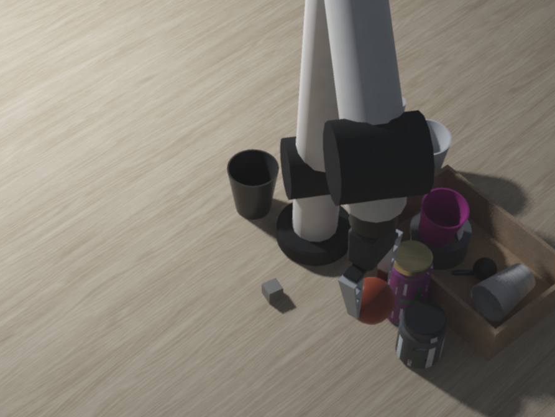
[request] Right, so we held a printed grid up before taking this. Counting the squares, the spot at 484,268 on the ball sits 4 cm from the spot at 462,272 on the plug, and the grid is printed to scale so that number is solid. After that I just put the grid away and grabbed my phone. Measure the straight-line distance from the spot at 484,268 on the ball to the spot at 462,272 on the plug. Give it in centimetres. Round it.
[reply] 4 cm
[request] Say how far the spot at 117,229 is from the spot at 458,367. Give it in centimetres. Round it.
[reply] 54 cm
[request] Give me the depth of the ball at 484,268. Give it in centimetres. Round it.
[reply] 150 cm
